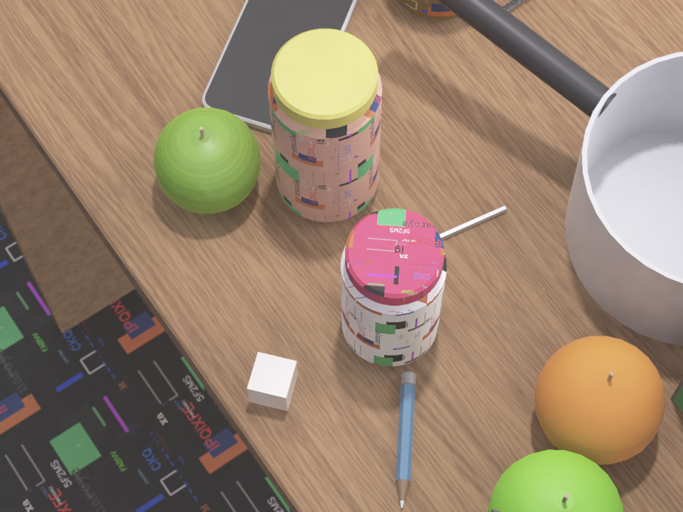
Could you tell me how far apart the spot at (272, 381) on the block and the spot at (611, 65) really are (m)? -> They're about 0.345 m apart.
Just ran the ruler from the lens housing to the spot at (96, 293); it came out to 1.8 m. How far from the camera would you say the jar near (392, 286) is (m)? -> 0.812 m.
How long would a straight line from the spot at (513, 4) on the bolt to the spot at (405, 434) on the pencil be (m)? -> Straight line: 0.328 m.
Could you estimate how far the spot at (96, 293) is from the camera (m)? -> The answer is 1.8 m.
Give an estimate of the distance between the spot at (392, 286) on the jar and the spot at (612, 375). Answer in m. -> I get 0.136 m.
